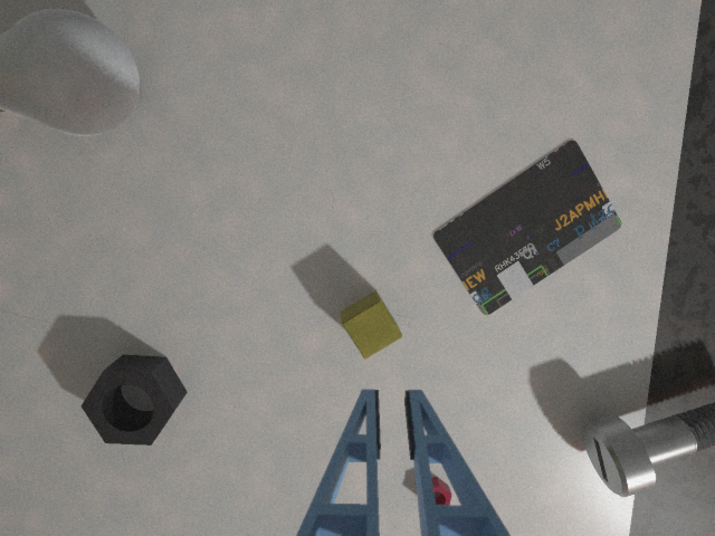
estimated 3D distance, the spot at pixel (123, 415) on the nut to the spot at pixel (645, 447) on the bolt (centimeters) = 26.8
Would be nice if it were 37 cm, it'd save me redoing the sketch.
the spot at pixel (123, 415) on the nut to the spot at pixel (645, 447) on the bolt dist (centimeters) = 26.8
